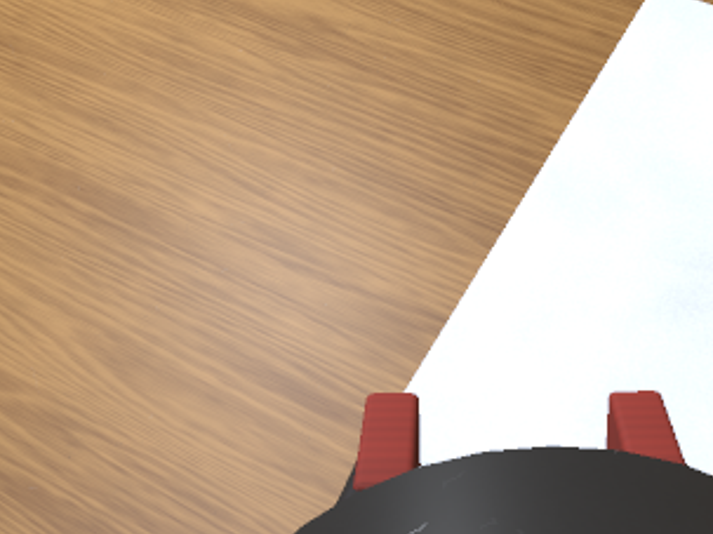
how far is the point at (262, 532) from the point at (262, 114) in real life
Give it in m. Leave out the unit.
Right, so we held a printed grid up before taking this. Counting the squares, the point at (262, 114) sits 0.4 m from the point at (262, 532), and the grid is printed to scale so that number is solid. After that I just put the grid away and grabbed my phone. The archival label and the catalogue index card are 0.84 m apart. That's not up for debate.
0.4
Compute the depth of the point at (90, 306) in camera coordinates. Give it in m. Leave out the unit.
0.92
